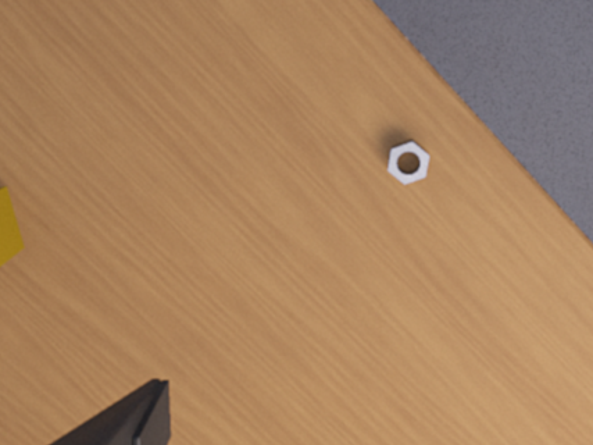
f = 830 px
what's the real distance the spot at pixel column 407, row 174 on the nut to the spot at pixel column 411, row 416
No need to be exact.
roughly 14 centimeters
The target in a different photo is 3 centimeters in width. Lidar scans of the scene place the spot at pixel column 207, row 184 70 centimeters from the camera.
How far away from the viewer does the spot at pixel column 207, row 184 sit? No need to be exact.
70 centimeters
